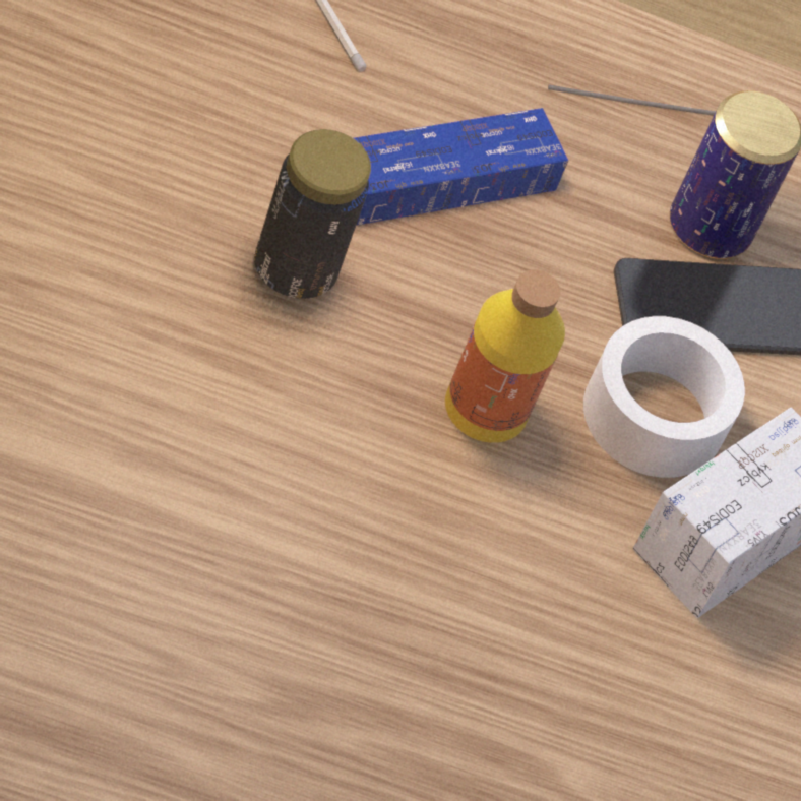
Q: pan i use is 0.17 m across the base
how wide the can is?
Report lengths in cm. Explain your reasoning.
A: Depth ≈ 222.2 cm
Edge pixels: (695, 155), (776, 195)
Apparent size = sqrt((776 - 695)^2 + (195 - 155)^2) = 90 px
Focal length ≈ 3100 px
True size = depth * apparent size / focal length = 222.2 * 90 / 3100 = 6.5 cm
